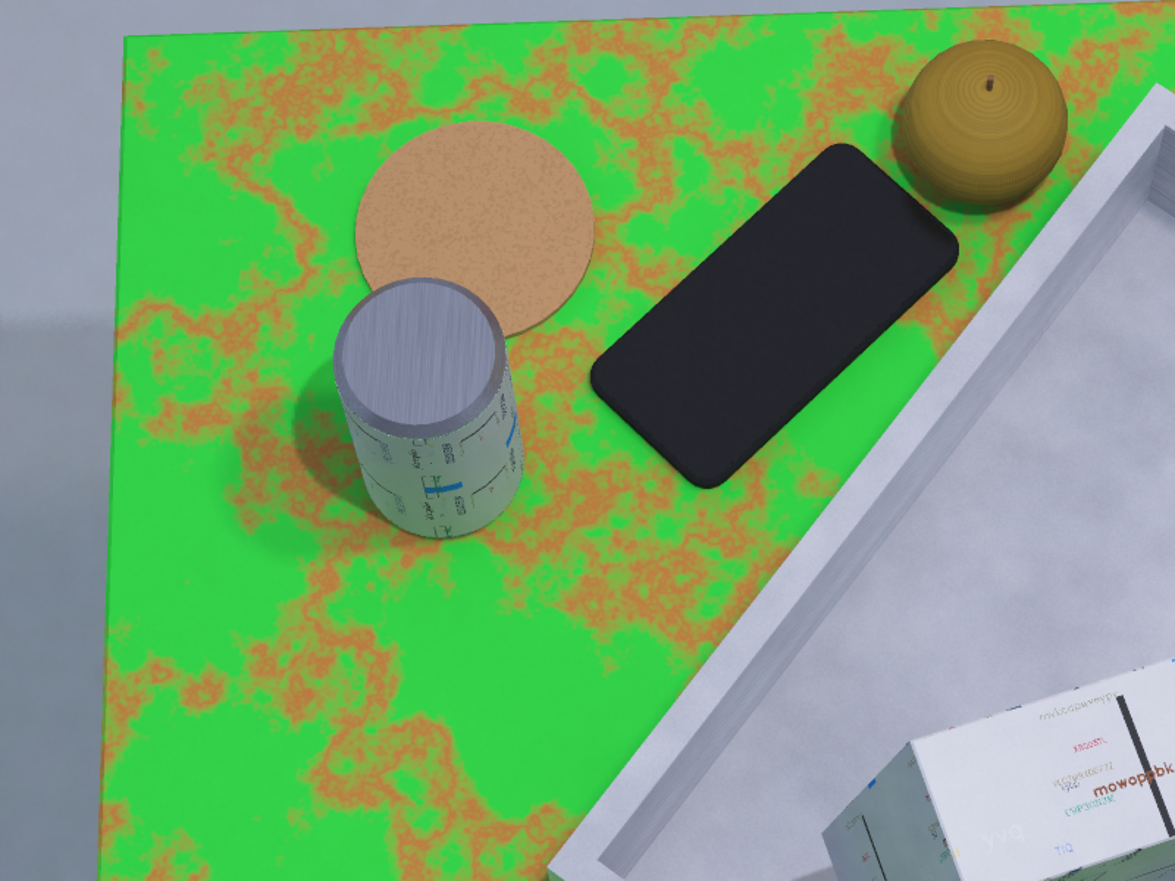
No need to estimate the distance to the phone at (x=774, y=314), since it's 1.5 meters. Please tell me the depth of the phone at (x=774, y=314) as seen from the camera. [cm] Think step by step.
Distance = 150.0 cm (from the question)
Answer: 150.0 cm
